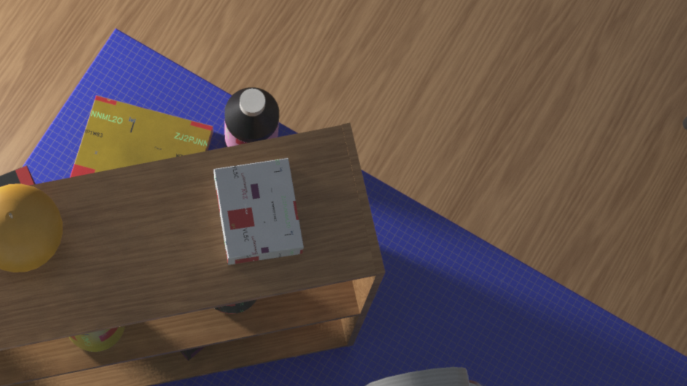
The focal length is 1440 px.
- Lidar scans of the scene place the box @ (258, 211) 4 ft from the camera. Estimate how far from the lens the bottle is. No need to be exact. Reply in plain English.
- That's 5 ft.
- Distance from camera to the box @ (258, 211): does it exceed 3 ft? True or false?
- True
